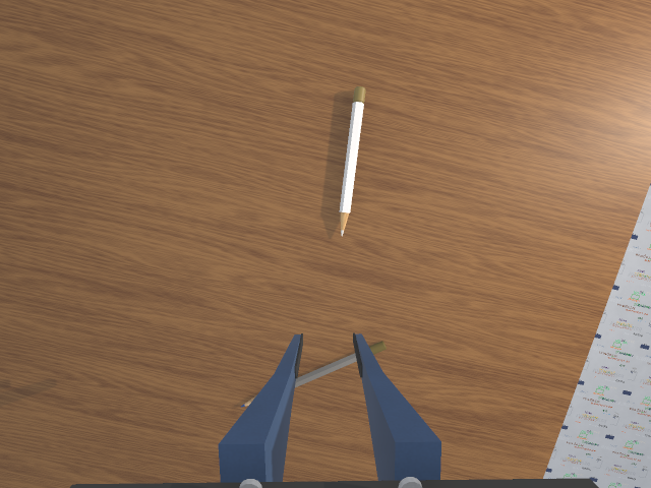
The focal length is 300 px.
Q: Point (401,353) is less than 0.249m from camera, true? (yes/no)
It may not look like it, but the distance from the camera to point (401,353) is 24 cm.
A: yes
